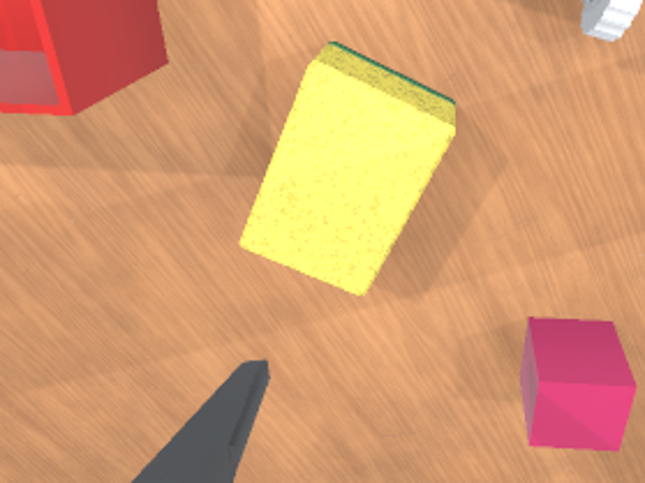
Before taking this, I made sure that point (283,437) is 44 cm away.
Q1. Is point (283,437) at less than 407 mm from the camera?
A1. Nope.

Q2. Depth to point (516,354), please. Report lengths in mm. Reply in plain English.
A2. The camera sees point (516,354) at a depth of 352 mm.

